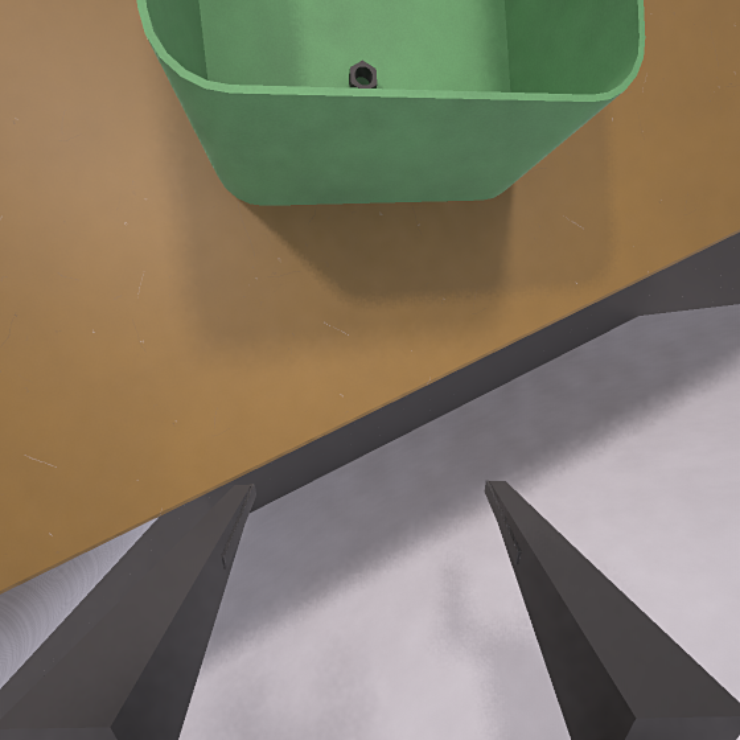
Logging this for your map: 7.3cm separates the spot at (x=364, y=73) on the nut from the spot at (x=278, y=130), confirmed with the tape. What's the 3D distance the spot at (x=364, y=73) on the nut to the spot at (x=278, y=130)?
That's given as 7.3cm.
